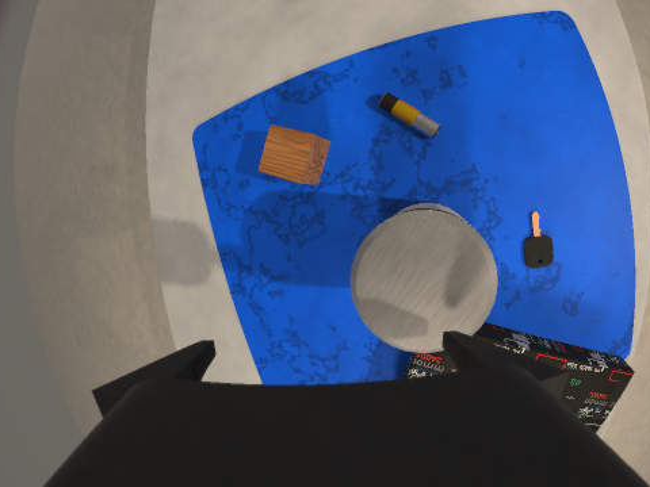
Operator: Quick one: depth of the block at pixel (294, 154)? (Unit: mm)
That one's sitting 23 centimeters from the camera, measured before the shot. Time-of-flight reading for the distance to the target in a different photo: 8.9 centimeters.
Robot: 230 mm
